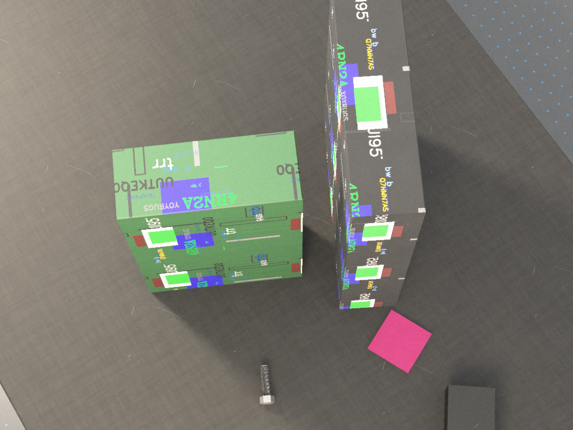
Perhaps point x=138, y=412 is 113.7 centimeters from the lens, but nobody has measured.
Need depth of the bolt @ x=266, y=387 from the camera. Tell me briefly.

The bolt @ x=266, y=387 has a depth from the camera of 114.3 centimeters.

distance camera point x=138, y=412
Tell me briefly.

The camera is separated from point x=138, y=412 by 114.5 centimeters.

